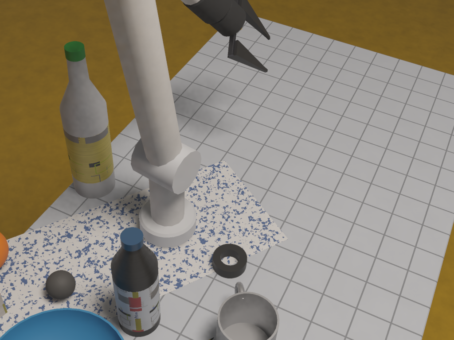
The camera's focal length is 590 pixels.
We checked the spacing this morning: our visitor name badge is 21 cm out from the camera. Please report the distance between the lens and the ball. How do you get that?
Physical size ≈ 4.5 cm
Edge pixels: (45, 284), (75, 284)
Apparent size = 75 - 45 = 30 px
Depth = focal length · physical size / apparent size = 590 · 4.5 / 30 = 88.5 cm
